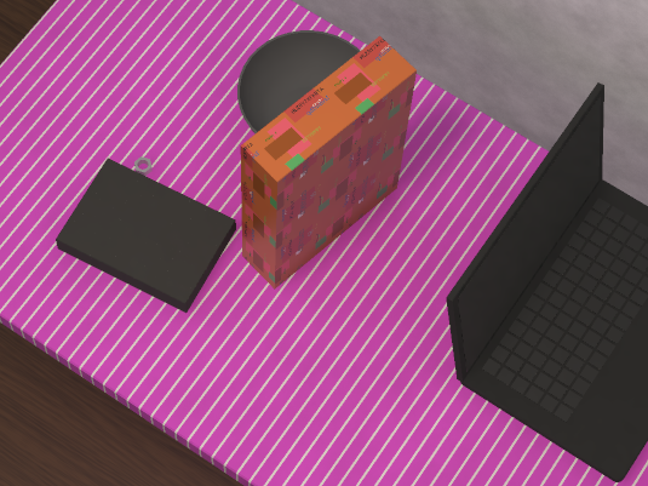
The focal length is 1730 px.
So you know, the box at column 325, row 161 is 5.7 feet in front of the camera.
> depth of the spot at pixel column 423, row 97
6.7 feet.
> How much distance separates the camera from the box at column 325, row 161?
5.7 feet.
